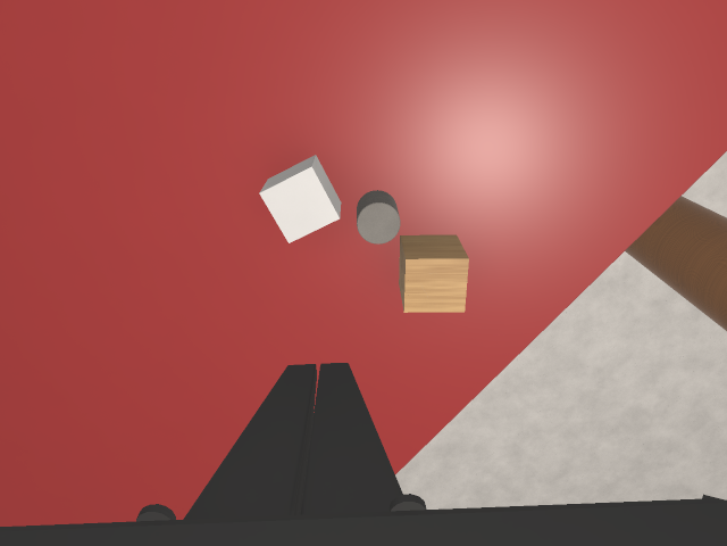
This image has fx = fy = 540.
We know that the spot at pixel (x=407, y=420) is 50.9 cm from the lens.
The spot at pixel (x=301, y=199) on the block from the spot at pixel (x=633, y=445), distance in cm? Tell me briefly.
It comes to 137.7 cm.

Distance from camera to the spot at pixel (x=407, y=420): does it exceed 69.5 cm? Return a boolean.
false

